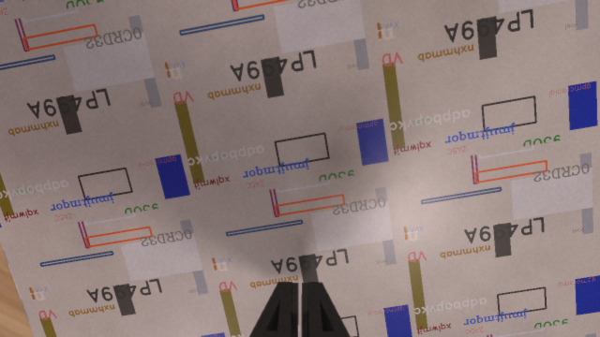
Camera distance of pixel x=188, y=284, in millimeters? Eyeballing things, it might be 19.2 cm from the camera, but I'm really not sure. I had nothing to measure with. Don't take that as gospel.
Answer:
approximately 143 millimetres
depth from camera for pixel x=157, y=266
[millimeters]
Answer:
approximately 142 millimetres
